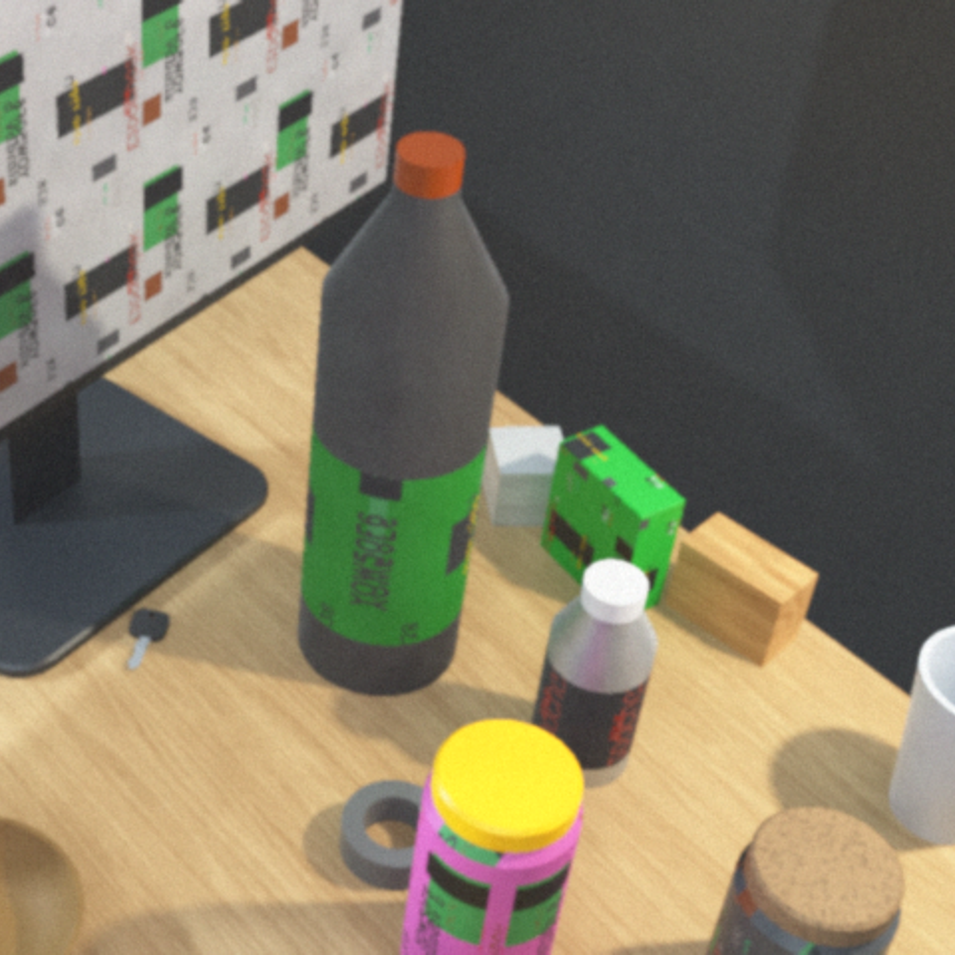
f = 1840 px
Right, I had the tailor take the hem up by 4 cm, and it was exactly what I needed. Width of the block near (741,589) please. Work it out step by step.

Distance ~ 100.5 cm
Edge pixels: (679, 552), (799, 627)
Size in the image = sqrt((799 - 679)**2 + (627 - 552)**2) = 142 px
Real size = distance * size in the image / focal length = 100.5 * 142 / 1840 = 7.8 cm
